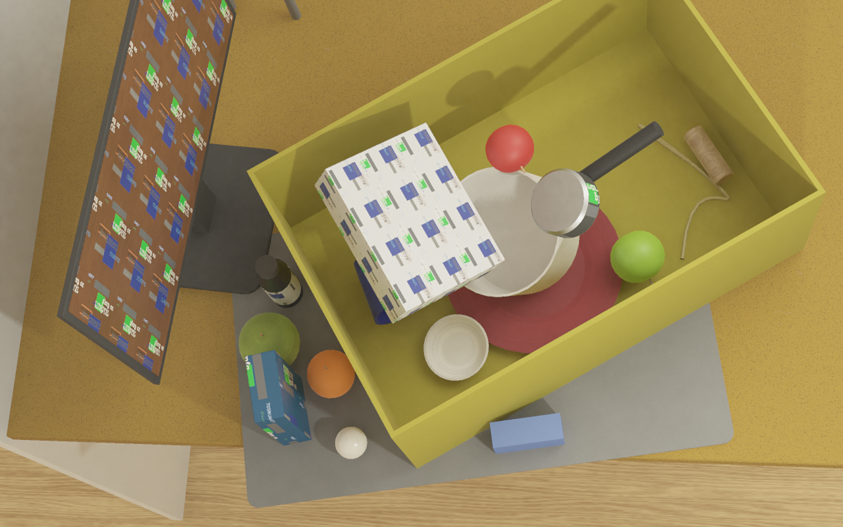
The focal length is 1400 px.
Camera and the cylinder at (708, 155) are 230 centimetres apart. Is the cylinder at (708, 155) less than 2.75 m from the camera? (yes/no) yes
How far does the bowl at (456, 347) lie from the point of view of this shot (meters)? around 2.29 m
